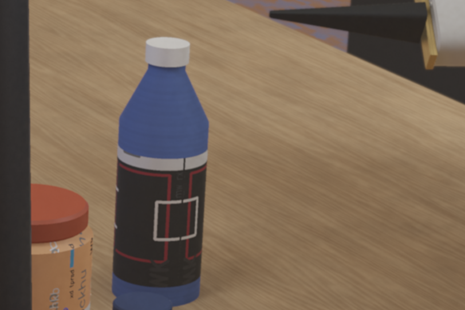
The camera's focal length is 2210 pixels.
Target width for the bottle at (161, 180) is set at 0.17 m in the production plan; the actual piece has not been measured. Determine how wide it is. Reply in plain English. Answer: The bottle at (161, 180) measures 0.06 m across.
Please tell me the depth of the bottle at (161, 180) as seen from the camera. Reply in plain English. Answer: The range from the camera to the bottle at (161, 180) is 1.51 m.
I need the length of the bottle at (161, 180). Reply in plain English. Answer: The overall length of the bottle at (161, 180) works out to 0.18 m.
